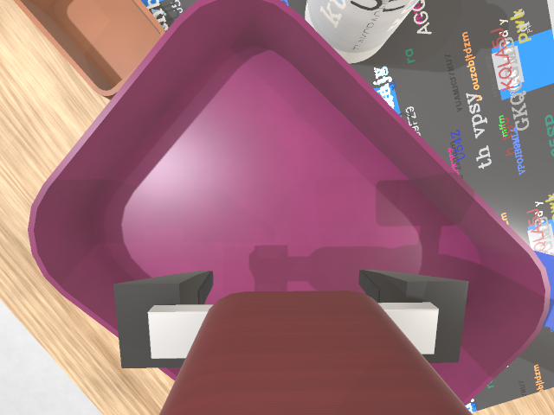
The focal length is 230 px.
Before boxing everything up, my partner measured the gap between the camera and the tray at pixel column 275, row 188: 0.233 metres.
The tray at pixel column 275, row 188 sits 0.233 metres from the camera.
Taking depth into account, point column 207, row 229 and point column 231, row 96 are 0.136 metres apart.
